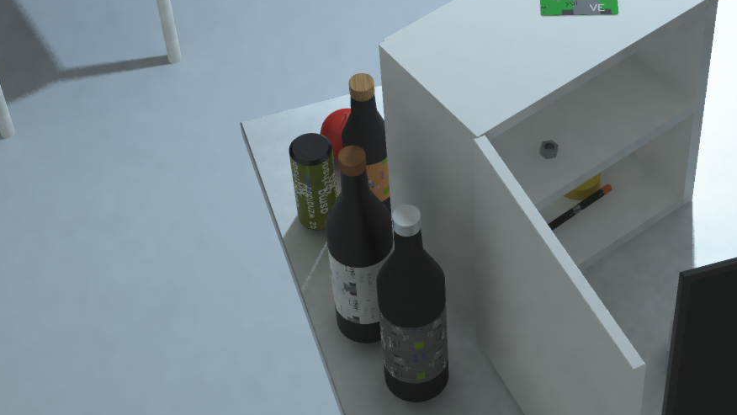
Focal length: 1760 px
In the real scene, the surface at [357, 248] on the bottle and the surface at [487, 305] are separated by 0.17 m, point to point.
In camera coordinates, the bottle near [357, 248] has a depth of 1.98 m.
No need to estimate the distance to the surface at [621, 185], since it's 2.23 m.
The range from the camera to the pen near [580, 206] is 2.2 m.
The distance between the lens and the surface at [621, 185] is 2.23 m.
